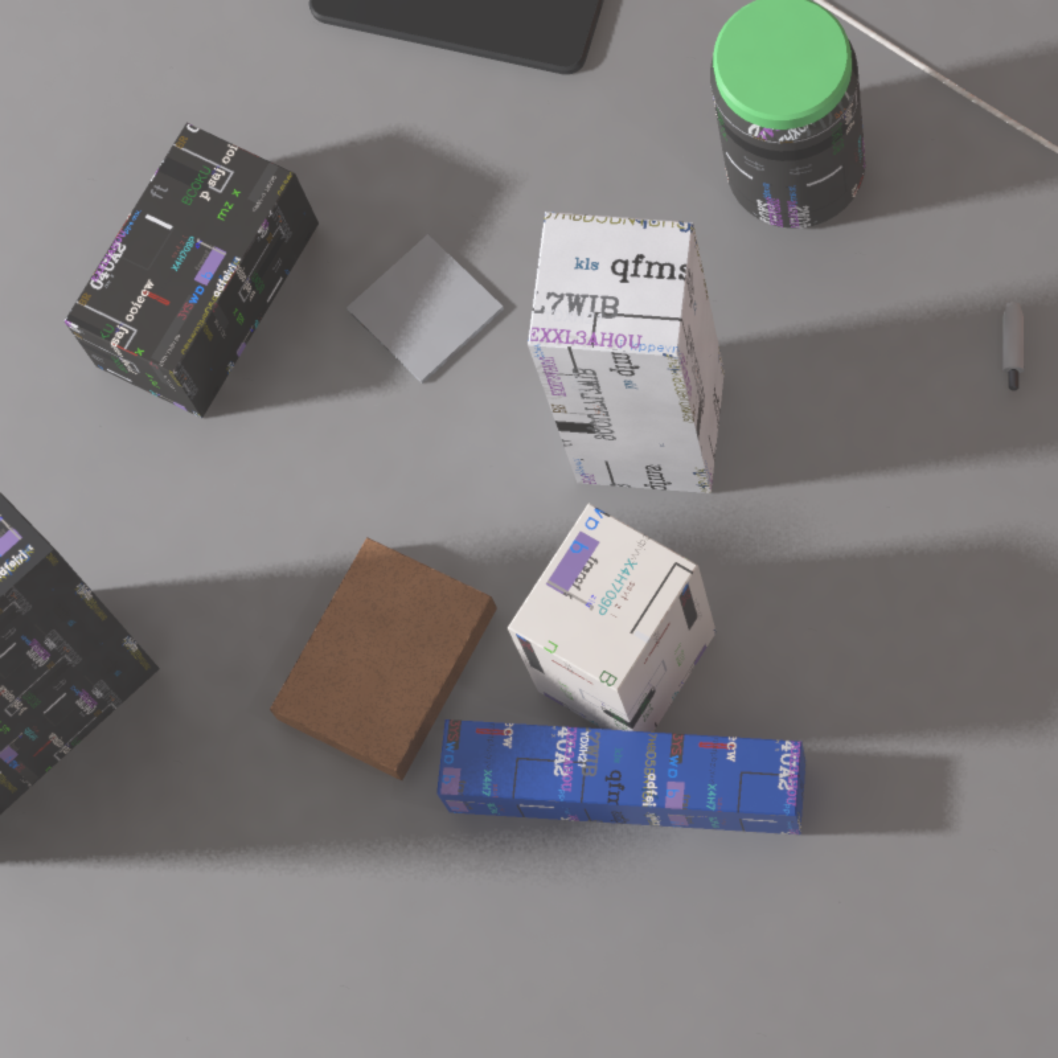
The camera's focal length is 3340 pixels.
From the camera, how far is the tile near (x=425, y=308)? The tile near (x=425, y=308) sits about 1.82 meters away.
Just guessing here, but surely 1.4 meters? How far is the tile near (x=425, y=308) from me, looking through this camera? 1.82 meters, roughly.
